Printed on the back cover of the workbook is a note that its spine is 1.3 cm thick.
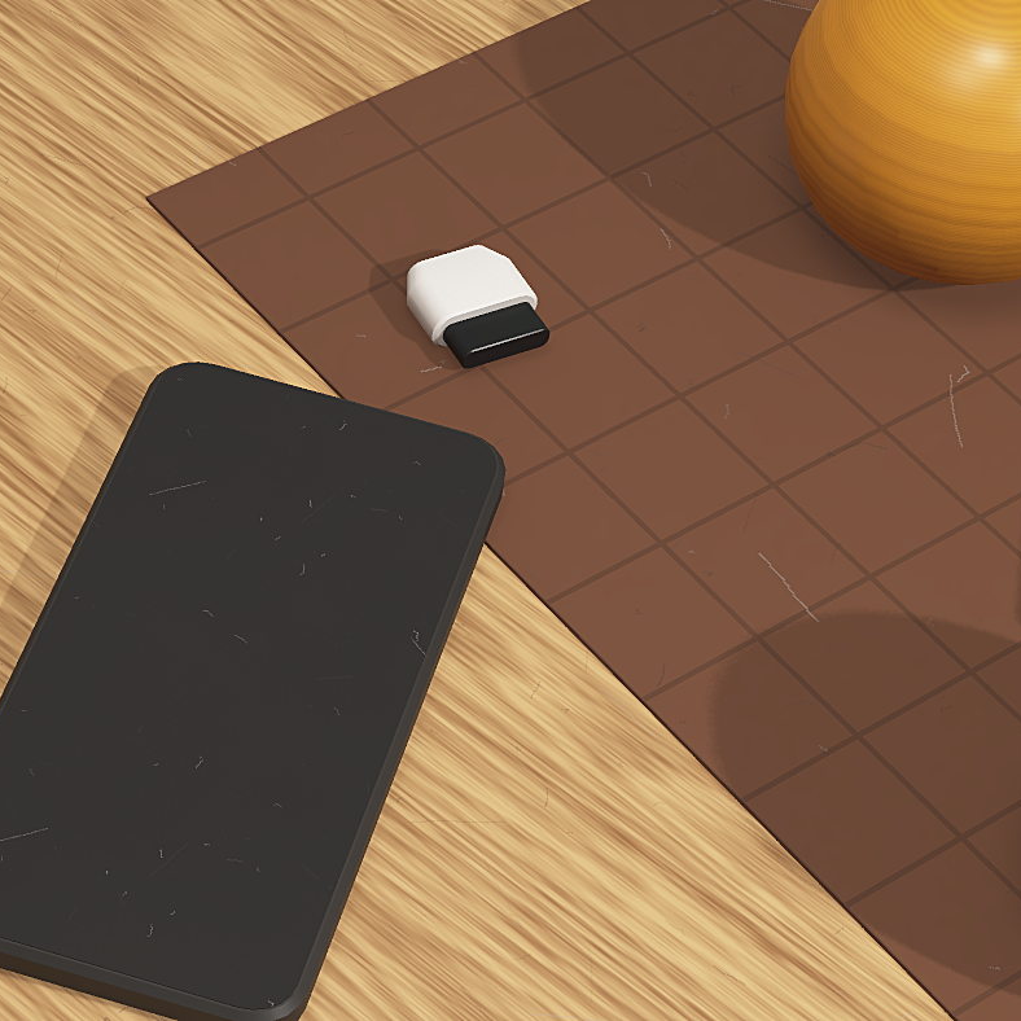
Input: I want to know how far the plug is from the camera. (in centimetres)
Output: 89
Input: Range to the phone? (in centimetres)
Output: 82
